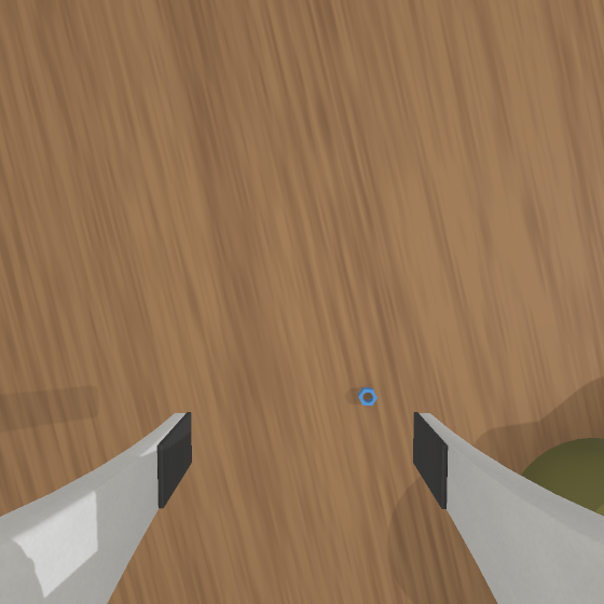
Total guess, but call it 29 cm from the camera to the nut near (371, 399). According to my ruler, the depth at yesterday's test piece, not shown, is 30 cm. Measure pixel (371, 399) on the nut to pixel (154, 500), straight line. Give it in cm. ~15 cm.
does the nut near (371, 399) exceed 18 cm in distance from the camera Yes.
